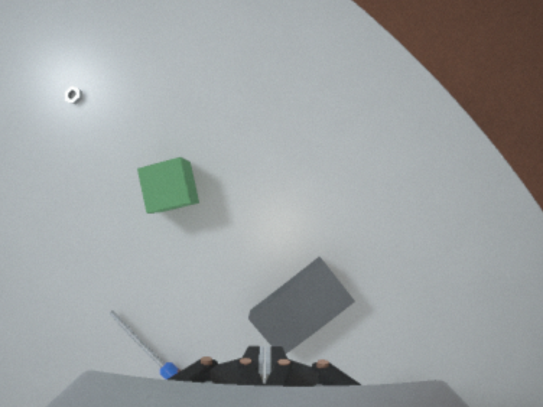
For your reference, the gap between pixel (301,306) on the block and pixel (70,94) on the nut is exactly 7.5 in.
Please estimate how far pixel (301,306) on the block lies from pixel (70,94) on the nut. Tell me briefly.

7.5 in

